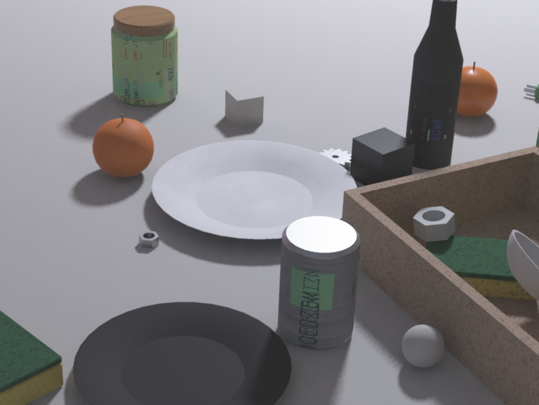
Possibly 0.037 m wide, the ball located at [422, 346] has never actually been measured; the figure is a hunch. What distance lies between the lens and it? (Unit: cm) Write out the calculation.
Actual size ≈ 3.9 cm
Opposite edges: (401, 346), (443, 346)
Size in pixels = 443 − 401 = 42 px
Focal length ≈ 1170 px
Depth = focal length × actual size ÷ size in pixels = 1170 × 3.9 ÷ 42 = 108.6 cm
